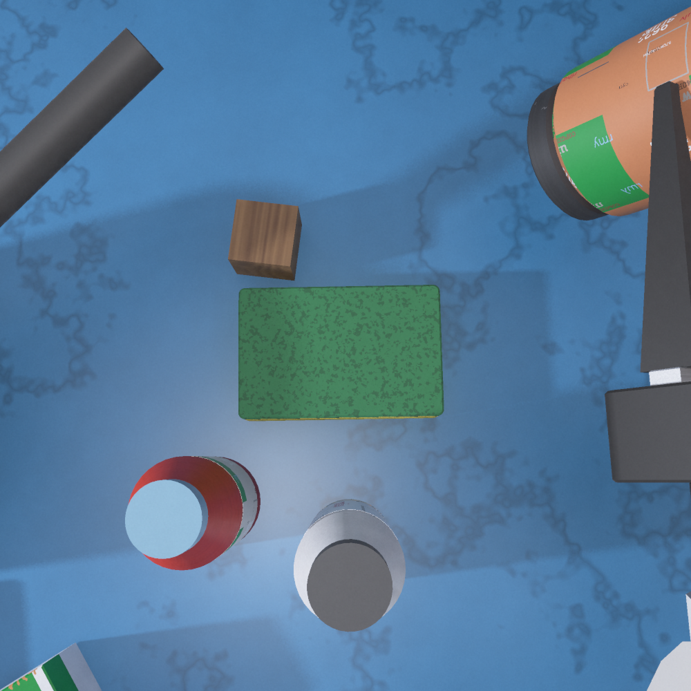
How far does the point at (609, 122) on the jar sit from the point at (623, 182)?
approximately 2.7 centimeters
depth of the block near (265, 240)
approximately 40.3 centimeters
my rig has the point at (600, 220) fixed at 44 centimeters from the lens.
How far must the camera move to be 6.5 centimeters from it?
37.5 centimeters
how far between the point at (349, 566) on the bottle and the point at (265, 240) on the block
approximately 19.4 centimeters
